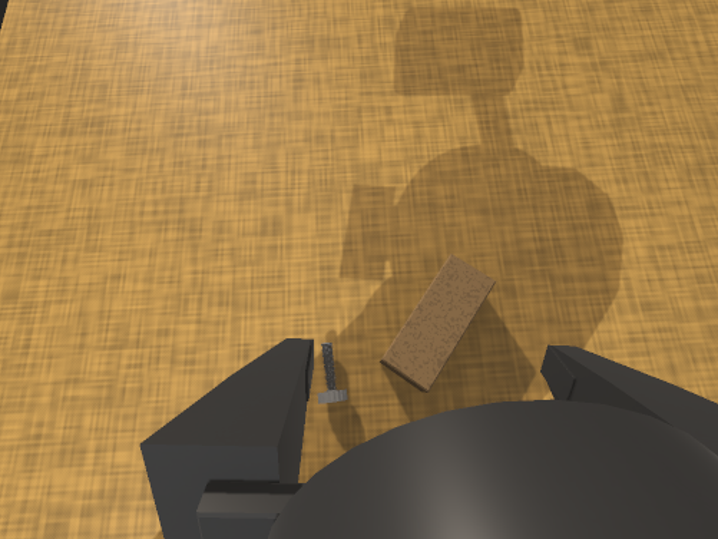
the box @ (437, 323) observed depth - 18.3 cm
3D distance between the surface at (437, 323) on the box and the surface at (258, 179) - 13.5 cm
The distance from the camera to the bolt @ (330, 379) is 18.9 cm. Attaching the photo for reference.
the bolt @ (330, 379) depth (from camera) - 18.9 cm
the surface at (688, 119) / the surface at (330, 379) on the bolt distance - 26.7 cm
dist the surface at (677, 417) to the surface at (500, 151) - 19.1 cm
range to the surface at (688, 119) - 23.9 cm
